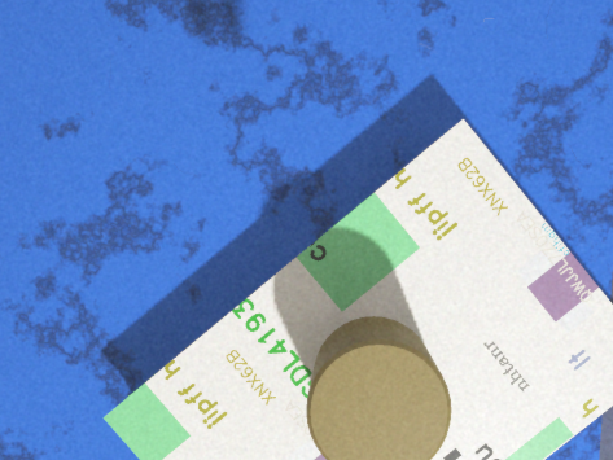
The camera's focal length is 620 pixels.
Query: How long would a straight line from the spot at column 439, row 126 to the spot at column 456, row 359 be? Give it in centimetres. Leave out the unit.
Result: 10
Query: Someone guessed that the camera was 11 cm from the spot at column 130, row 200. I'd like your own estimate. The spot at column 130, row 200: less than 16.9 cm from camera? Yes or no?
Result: no
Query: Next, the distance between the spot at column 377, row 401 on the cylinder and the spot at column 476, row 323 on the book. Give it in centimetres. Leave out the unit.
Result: 6.5
